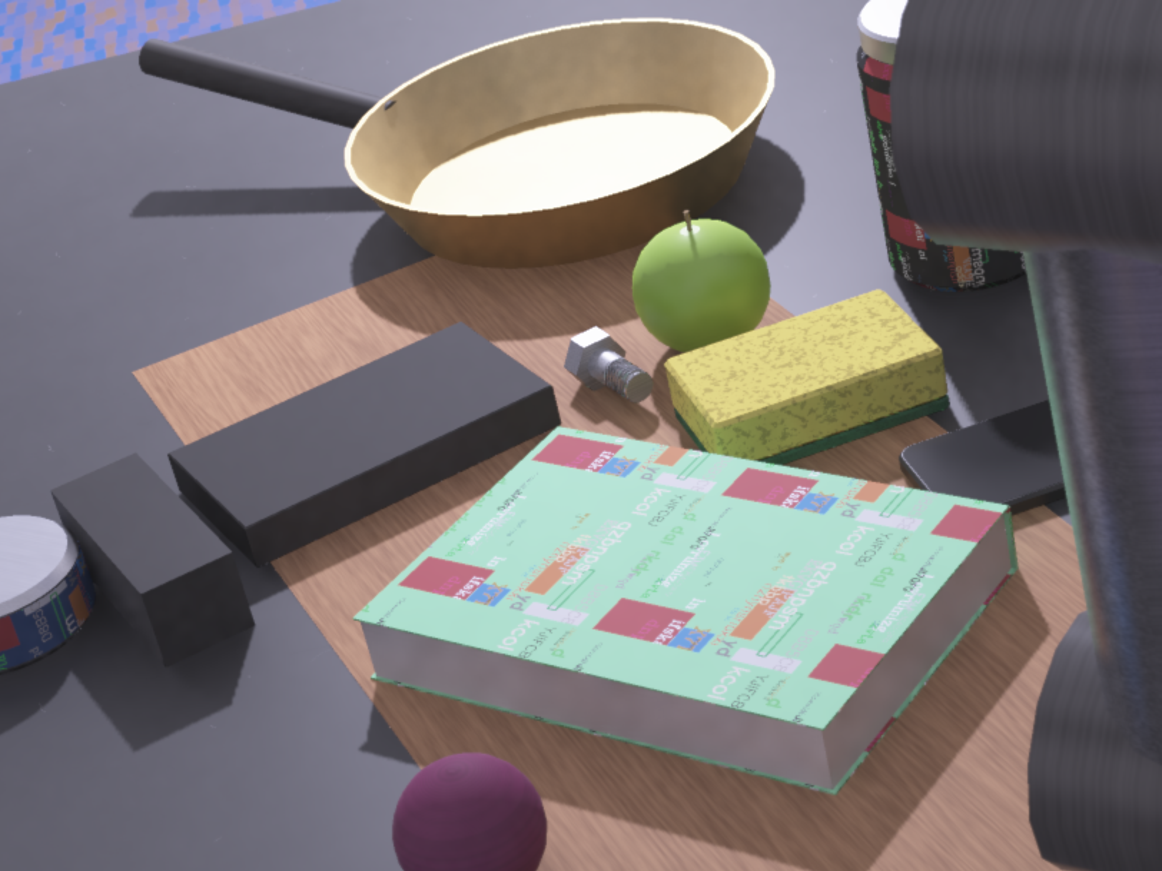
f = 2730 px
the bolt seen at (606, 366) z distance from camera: 1299 mm
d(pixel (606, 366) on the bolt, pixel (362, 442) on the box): 121 mm
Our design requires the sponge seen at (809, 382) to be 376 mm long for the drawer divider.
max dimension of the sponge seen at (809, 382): 119 mm
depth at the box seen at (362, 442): 1273 mm
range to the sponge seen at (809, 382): 1223 mm
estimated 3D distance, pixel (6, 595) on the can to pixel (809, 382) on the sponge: 366 mm
